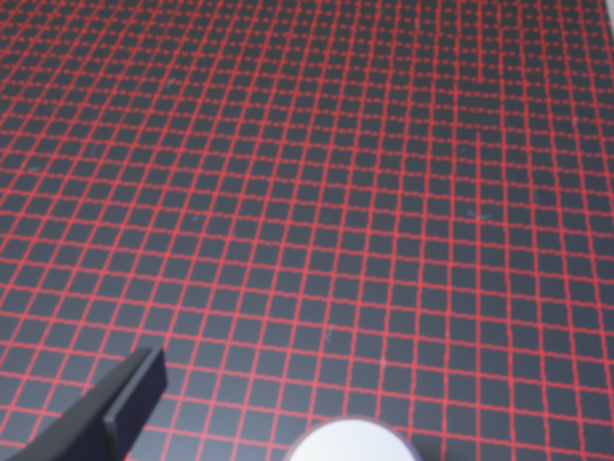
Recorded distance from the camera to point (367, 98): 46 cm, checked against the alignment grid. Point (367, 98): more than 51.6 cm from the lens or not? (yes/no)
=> no
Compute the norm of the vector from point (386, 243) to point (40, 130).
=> 28 cm
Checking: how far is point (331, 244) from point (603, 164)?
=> 21 cm
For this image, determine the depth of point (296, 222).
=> 39.2 cm
